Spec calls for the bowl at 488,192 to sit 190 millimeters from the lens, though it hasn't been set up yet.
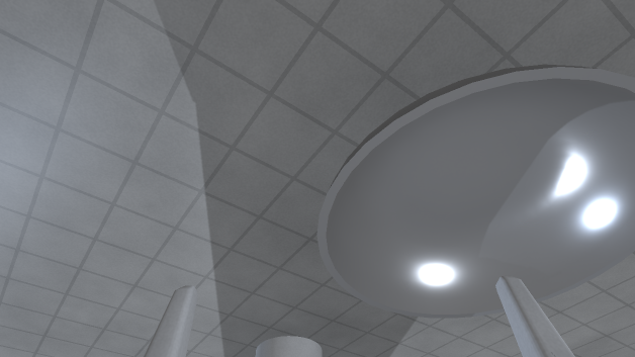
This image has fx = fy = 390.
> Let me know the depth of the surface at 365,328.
Around 234 millimeters.
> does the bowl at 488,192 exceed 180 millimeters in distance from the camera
No.
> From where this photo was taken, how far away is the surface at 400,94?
Approximately 129 millimeters.
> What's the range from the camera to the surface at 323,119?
134 millimeters from the camera.
